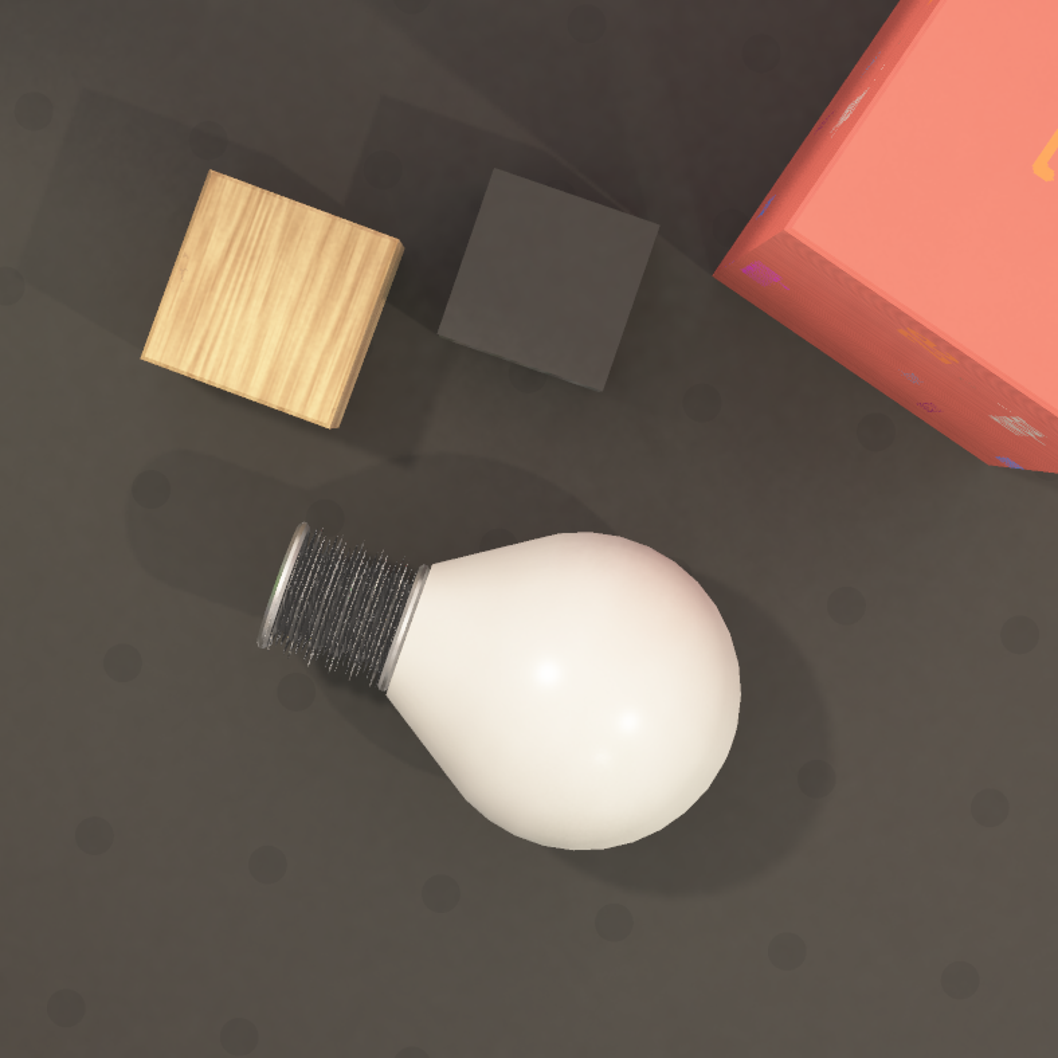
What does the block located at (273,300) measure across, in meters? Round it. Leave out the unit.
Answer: 0.04
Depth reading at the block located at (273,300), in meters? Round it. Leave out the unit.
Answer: 0.63
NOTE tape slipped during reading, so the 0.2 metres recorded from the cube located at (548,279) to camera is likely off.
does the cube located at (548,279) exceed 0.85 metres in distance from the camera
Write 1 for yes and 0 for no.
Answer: 0
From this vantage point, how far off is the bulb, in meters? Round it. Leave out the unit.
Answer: 0.62
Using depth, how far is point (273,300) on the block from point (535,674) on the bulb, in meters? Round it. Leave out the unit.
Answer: 0.09
